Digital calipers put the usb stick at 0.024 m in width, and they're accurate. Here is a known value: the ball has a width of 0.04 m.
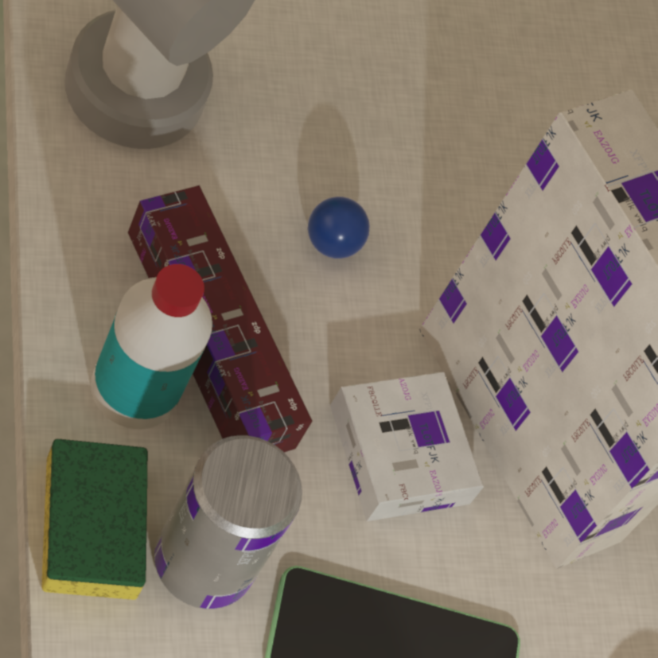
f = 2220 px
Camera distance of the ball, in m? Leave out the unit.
1.44
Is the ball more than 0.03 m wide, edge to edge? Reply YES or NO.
YES
